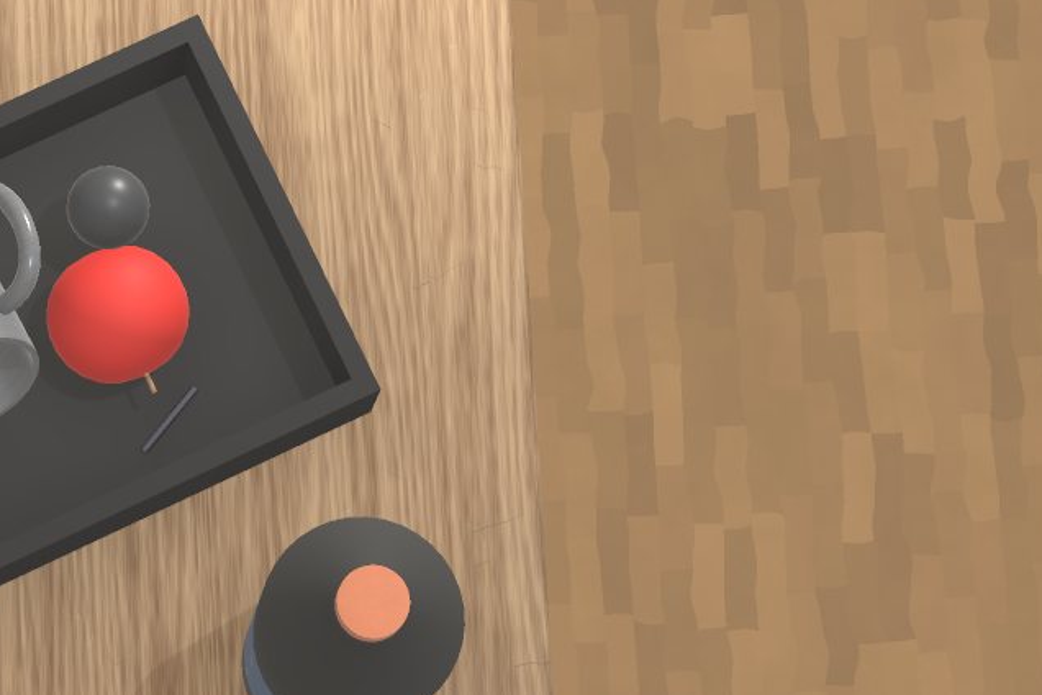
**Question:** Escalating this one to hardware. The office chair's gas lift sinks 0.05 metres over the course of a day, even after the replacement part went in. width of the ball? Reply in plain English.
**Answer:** I'd say 0.04 metres.

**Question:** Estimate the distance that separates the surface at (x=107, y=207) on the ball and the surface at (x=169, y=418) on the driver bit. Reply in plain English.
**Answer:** Roughly 0.12 metres.

